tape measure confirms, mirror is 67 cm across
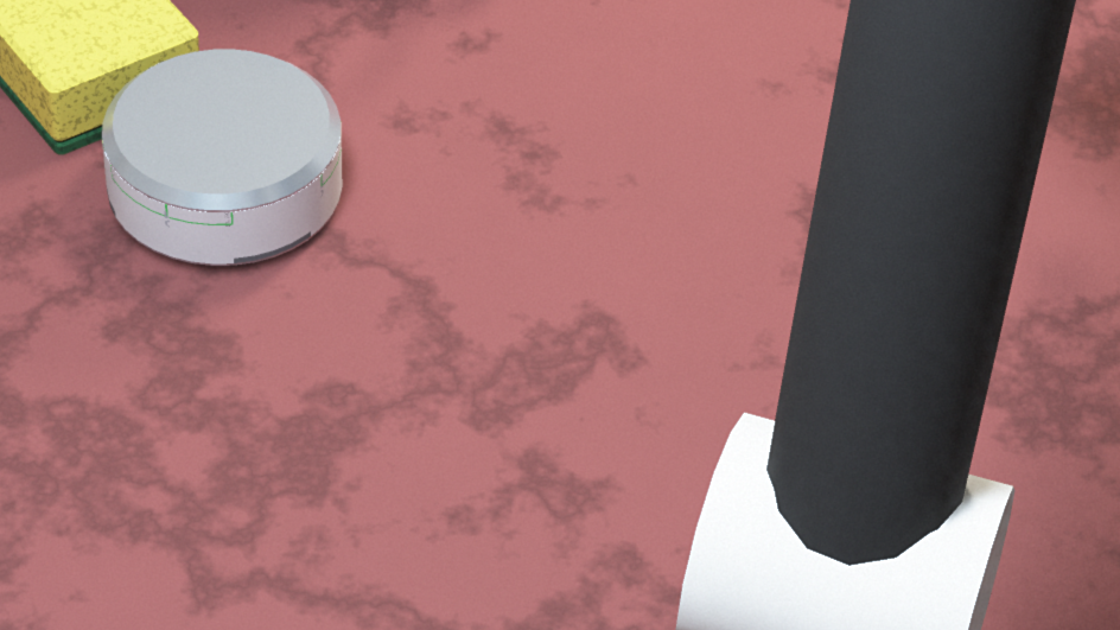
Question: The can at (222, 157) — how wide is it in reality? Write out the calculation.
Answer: Distance ≈ 110.6 cm
Edges: (103, 157), (341, 157)
Span in pixels = 341 - 103 = 238 px
Focal length ≈ 3130 px
True span = distance × span in pixels / focal length = 110.6 × 238 / 3130 = 8.4 cm
